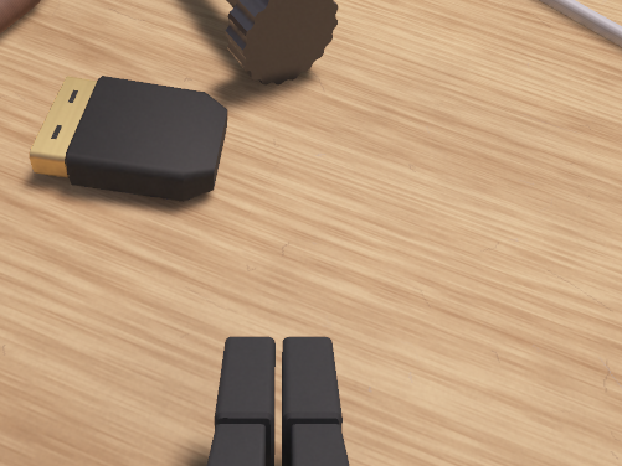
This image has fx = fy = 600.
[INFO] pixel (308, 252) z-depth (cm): 13
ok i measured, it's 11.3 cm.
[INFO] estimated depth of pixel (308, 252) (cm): 11.3
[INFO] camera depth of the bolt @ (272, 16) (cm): 12.6
